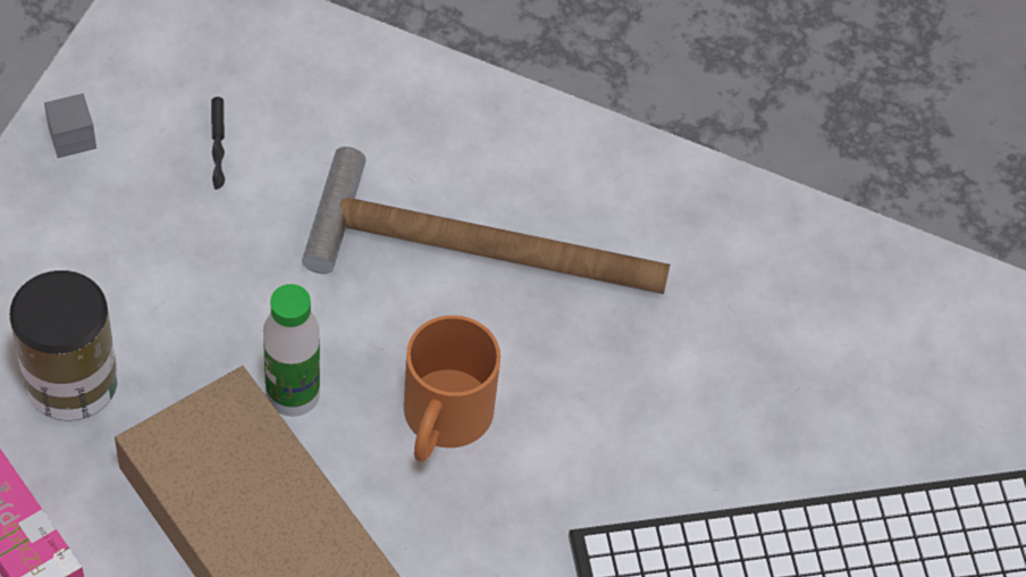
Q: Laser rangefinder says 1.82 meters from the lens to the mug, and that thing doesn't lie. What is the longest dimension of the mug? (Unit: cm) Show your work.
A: Depth ≈ 182.0 cm (as stated)
Edge pixels: (448, 447), (455, 315)
Span in the image = sqrt((455 - 448)^2 + (447 - 315)^2) = 132 px
Focal length ≈ 2370 px
Actual span = depth * span in the image / focal length = 182.0 * 132 / 2370 = 10.1 cm
